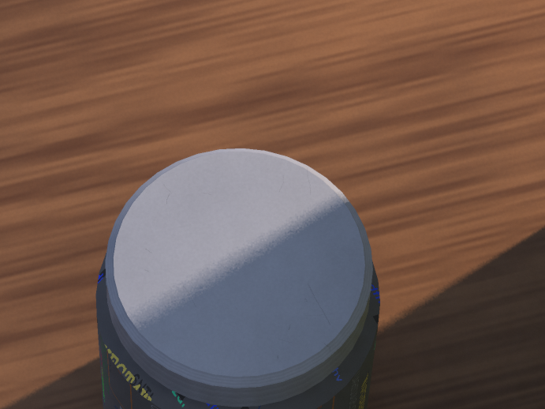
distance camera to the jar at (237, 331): 665 mm.
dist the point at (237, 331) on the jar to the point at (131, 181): 134 mm.
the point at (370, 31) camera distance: 816 mm.
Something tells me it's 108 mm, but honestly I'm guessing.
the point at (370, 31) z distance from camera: 816 mm.
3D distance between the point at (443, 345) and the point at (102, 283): 119 mm.
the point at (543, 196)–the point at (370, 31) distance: 71 mm.
